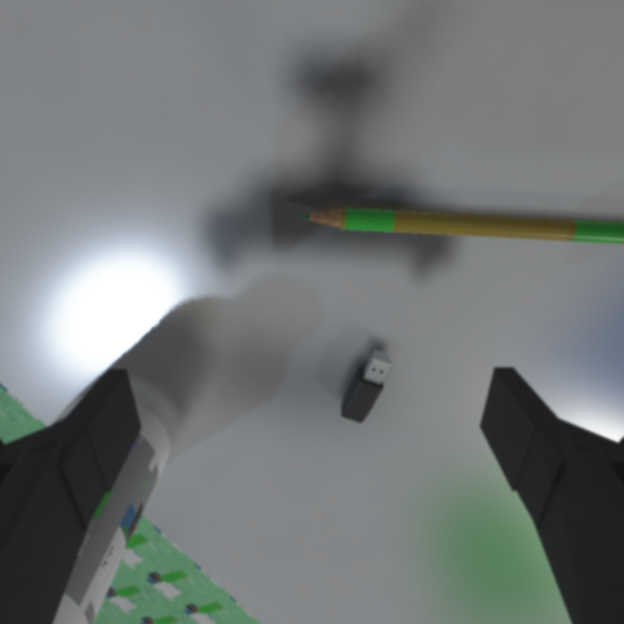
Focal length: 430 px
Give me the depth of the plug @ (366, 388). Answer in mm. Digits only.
185

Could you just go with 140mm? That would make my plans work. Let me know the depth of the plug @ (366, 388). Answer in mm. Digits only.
185

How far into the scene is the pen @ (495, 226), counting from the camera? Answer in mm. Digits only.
155

